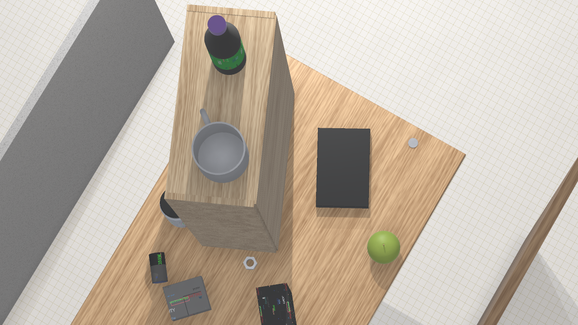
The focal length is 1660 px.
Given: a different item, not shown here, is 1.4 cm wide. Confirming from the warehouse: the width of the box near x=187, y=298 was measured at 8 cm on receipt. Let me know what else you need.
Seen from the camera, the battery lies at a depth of 328 cm.
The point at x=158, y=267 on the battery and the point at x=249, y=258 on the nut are 18 cm apart.
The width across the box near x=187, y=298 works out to 8 cm.
